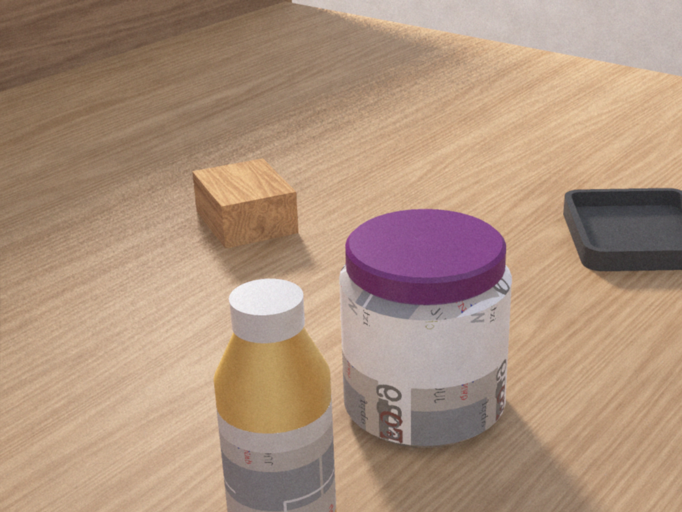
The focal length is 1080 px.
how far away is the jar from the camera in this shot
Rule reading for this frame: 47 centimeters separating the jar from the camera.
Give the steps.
Distance: about 47.0 cm (from the question)
So the depth is 47.0 cm.
